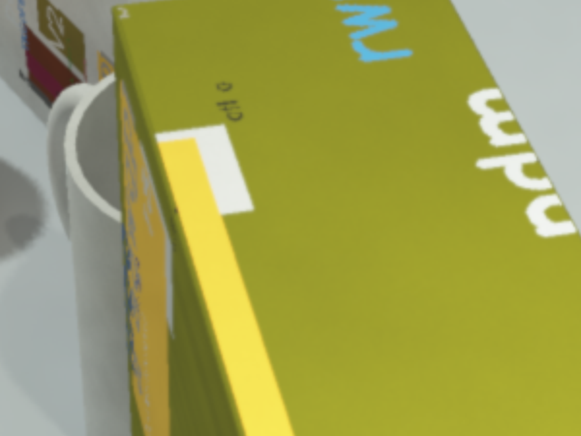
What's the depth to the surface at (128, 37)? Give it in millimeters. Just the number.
305
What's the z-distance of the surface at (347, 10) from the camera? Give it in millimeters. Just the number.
313
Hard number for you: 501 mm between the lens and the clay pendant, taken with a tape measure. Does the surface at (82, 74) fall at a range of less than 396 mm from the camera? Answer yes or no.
no
